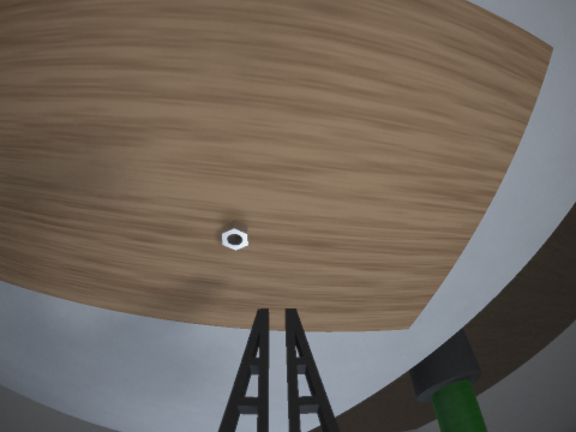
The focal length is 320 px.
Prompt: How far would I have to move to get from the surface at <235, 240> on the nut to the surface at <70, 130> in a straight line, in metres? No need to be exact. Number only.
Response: 0.1

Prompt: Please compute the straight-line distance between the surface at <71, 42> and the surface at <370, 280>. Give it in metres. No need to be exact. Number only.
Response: 0.21

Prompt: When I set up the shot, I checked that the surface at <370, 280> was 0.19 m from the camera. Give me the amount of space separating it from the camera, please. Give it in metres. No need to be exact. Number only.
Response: 0.19

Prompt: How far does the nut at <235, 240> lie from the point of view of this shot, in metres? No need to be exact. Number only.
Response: 0.16

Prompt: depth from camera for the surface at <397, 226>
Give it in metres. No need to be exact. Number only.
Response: 0.16

